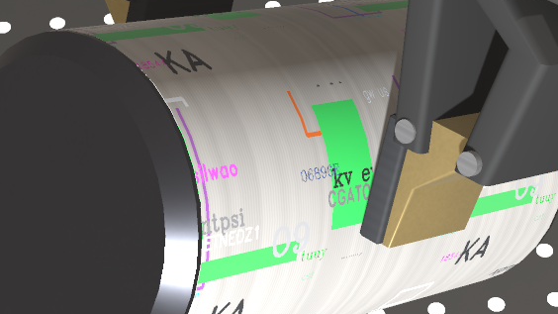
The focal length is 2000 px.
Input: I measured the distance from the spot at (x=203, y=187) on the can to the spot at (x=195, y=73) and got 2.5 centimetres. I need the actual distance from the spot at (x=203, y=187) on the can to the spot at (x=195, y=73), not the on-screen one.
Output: 2.5 centimetres.
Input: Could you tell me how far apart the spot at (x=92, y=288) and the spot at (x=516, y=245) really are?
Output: 11.6 centimetres.
